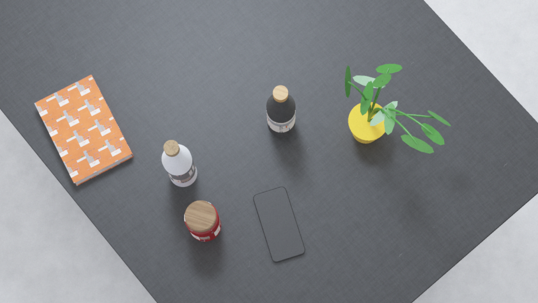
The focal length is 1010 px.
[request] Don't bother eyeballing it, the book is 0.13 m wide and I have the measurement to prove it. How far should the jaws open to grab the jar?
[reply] 0.06 m.
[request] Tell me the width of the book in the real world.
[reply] 0.13 m.
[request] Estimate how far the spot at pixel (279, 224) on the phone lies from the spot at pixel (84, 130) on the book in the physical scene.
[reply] 0.44 m.
